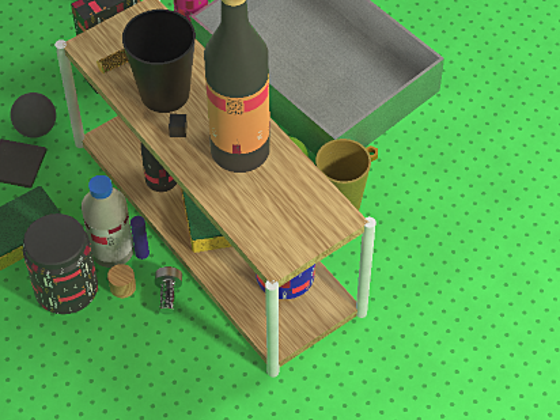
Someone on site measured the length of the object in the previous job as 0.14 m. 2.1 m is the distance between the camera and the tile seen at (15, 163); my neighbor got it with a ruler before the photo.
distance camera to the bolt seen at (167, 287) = 1.95 m
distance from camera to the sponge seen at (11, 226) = 2 m
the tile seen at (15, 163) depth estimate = 2.1 m
